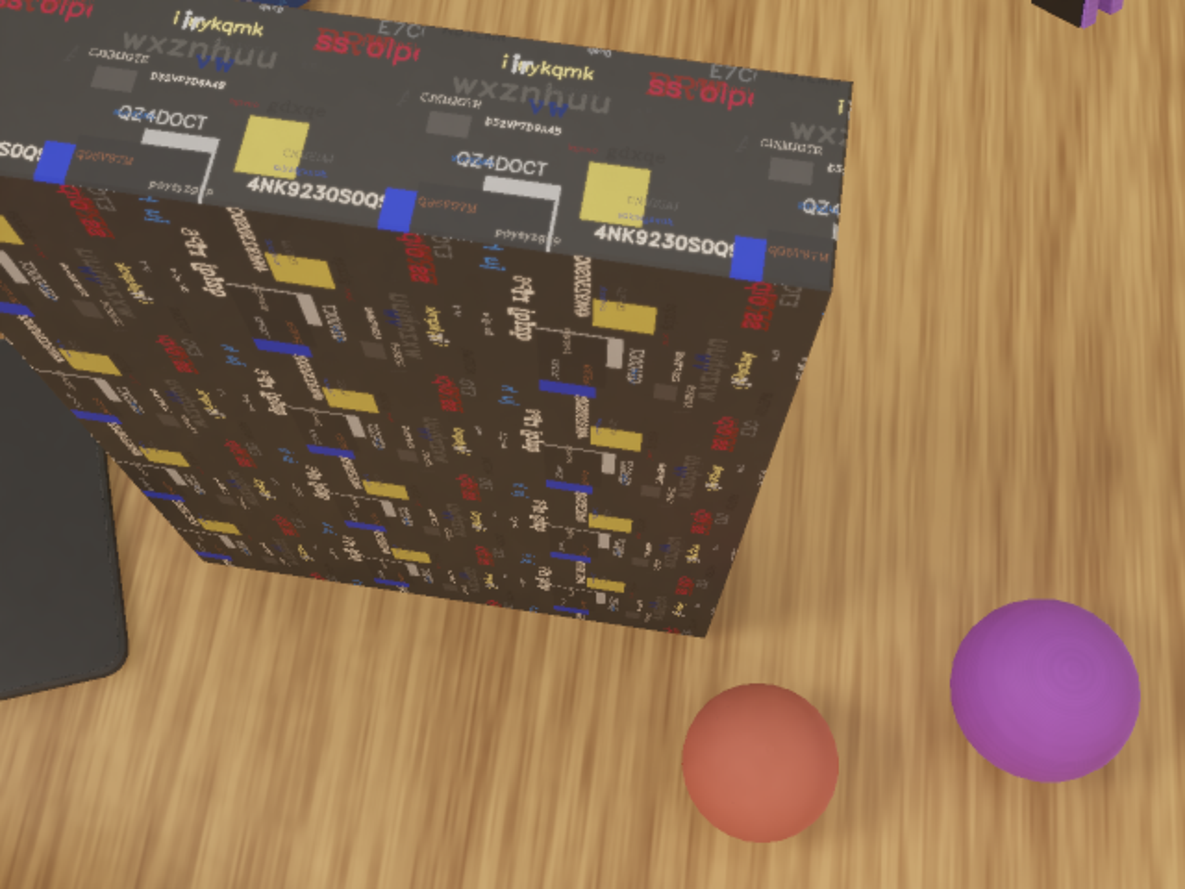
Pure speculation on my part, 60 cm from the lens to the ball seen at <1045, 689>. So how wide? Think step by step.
Depth: about 49.4 cm
Opposite edges: (959, 647), (1129, 732)
Size in pixels = sqrt((1129 - 959)^2 + (732 - 647)^2) = 190 px
Focal length: about 1380 px
Real size = depth * size in pixels / focal length = 49.4 * 190 / 1380 = 6.8 cm
